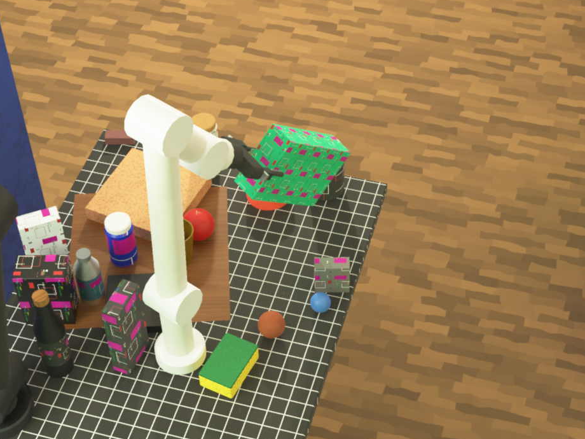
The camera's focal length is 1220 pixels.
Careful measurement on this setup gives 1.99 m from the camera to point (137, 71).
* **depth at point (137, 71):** 1.99 m.
